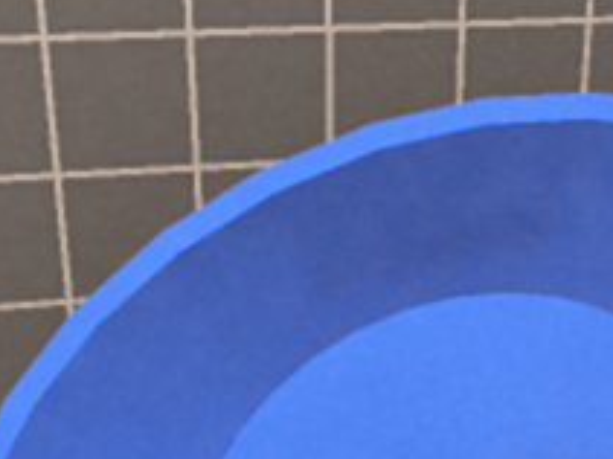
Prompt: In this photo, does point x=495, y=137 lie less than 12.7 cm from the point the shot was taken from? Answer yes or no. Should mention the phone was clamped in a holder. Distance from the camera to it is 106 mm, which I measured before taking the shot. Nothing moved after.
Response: Yes.

